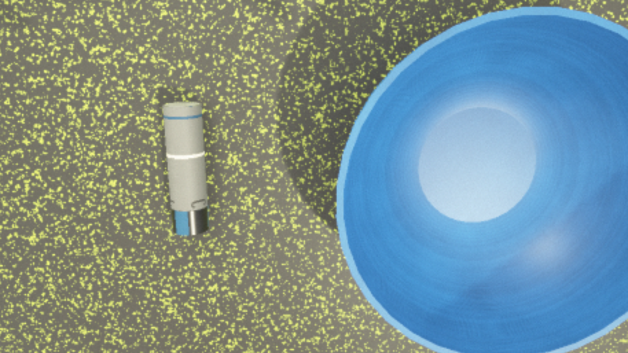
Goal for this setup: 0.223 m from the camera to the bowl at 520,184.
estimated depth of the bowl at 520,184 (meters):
0.283
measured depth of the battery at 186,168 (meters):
0.26
